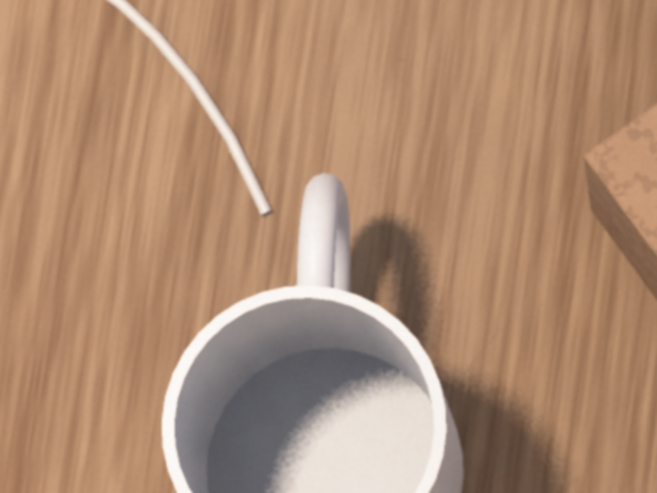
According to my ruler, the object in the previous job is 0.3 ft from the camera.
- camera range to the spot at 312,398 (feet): 4.6
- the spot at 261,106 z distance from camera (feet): 4.7
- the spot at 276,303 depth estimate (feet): 4.4
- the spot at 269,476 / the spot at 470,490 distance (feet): 0.2
